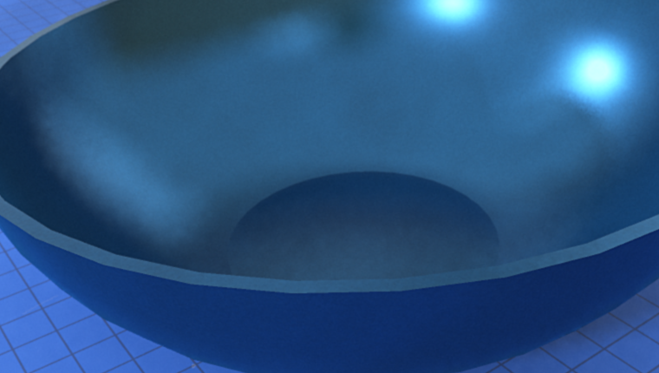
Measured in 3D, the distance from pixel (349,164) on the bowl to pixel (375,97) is 2.8 cm.
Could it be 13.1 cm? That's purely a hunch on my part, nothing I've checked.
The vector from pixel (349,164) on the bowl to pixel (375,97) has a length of 2.8 cm.
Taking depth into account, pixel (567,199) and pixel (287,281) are 12.5 cm apart.
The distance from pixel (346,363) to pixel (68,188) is 10.7 cm.
